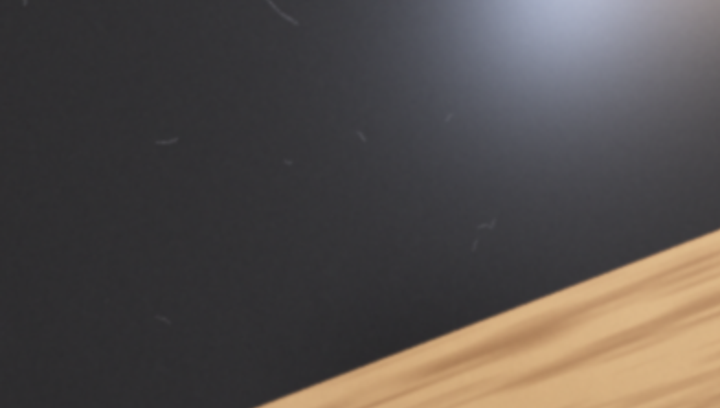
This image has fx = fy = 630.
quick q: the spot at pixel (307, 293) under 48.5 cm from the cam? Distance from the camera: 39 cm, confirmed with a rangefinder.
yes
